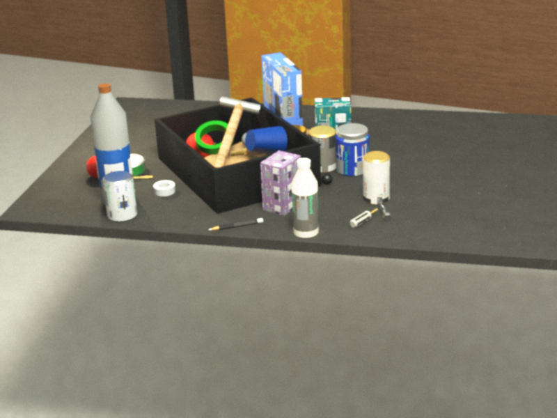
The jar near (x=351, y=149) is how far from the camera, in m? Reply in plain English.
I'd estimate 2.66 m.
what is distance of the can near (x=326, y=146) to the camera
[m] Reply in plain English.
Somewhere near 2.69 m.
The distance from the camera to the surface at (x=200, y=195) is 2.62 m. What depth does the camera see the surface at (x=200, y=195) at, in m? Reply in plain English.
The camera is 2.62 m from the surface at (x=200, y=195).
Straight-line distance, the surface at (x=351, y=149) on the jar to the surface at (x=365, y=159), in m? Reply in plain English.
0.16 m
